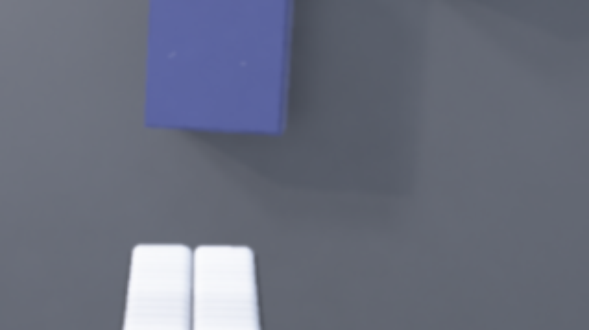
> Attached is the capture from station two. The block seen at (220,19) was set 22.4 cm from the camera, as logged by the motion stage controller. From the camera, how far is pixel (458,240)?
approx. 26.5 cm
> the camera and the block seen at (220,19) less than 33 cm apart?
yes
